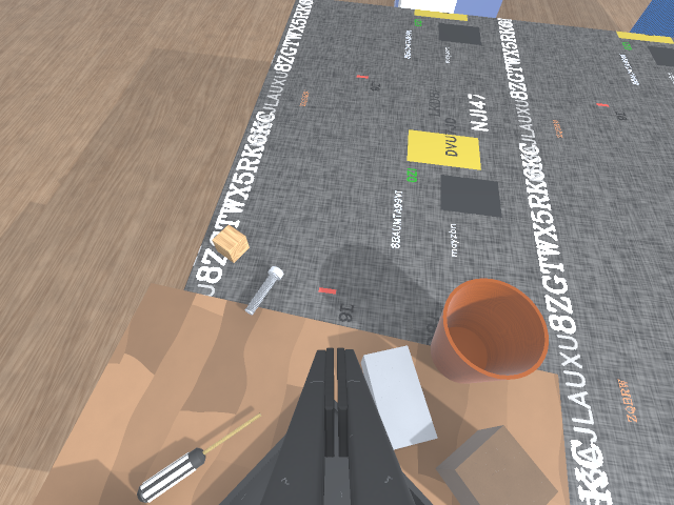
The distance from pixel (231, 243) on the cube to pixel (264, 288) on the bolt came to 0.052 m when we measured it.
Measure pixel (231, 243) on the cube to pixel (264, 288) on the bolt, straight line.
0.052 m

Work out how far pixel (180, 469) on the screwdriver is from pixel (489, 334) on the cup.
about 0.247 m

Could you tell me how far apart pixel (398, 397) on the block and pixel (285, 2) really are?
about 1.794 m

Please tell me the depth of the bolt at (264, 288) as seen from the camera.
about 0.312 m

